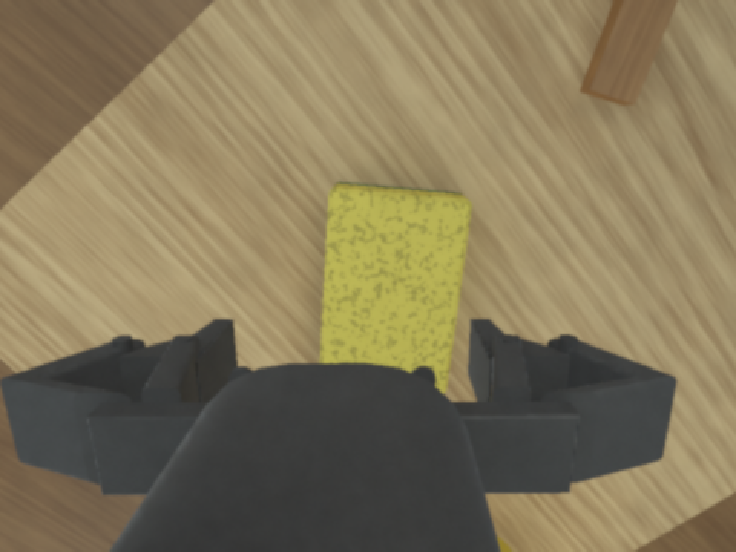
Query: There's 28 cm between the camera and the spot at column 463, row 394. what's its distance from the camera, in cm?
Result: 28 cm
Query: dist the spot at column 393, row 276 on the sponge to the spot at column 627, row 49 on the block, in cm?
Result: approximately 14.7 cm
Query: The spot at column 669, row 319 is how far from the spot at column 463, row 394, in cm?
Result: approximately 12.1 cm
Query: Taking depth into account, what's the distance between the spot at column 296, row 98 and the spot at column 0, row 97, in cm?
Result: approximately 14.1 cm
